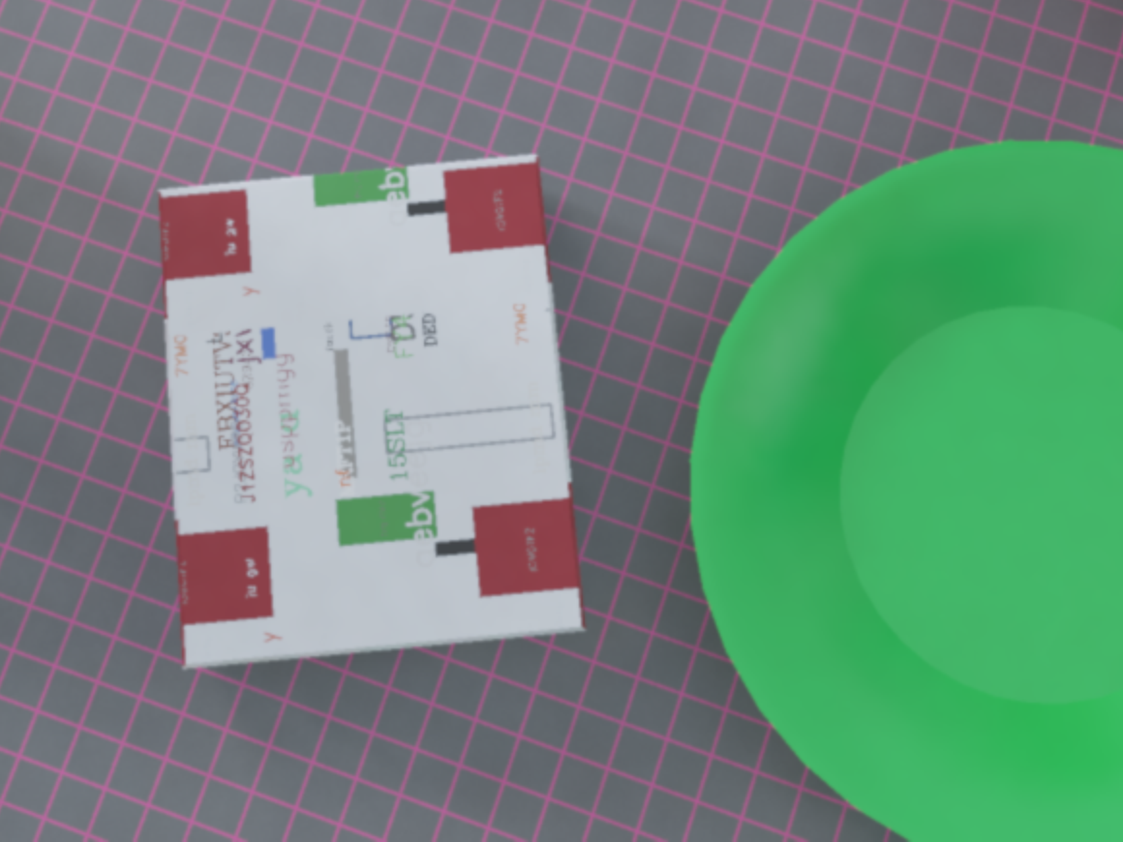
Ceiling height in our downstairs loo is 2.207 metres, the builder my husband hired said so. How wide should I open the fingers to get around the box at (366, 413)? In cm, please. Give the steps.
Distance from the camera ≈ 34.6 cm
Edge pixels: (172, 429), (561, 392)
Span in pixels = √((561 - 172)² + (429 - 392)²) = 391 px
Focal length ≈ 1810 px
Actual span = distance from the camera · span in pixels / focal length = 34.6 · 391 / 1810 = 7.5 cm
